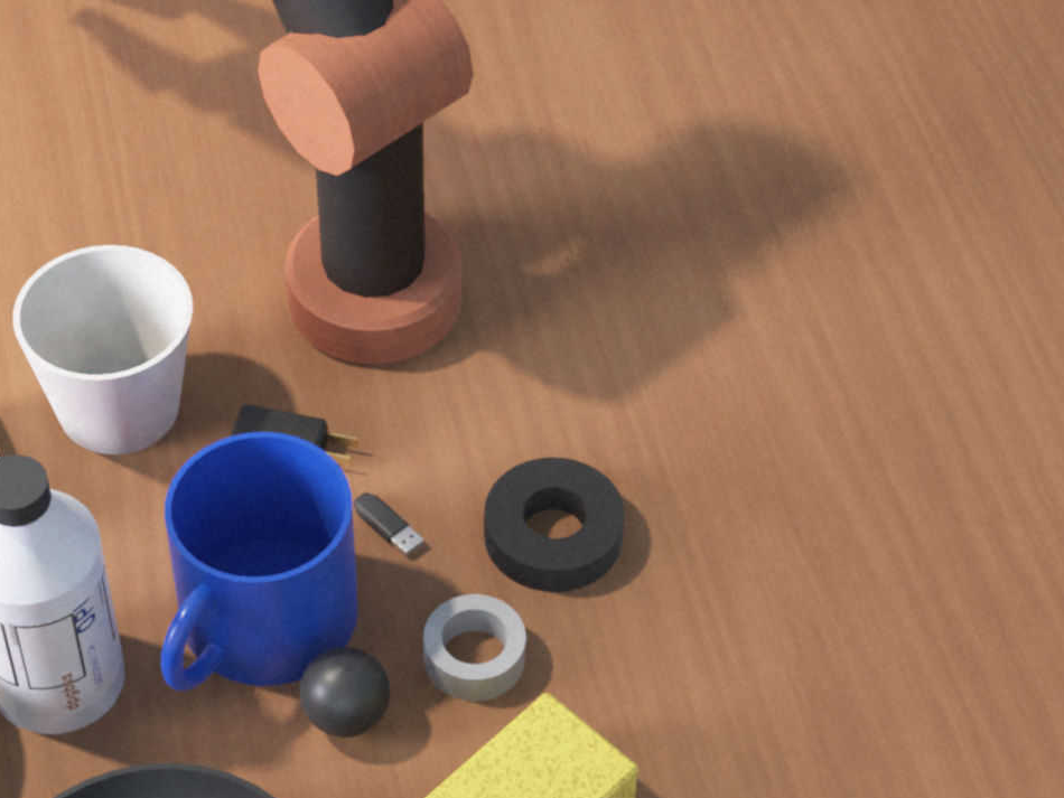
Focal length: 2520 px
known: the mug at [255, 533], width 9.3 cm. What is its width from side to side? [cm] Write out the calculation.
Physical size = 9.3 cm (given)
There's nothing to calculate: the width is 9.3 cm.
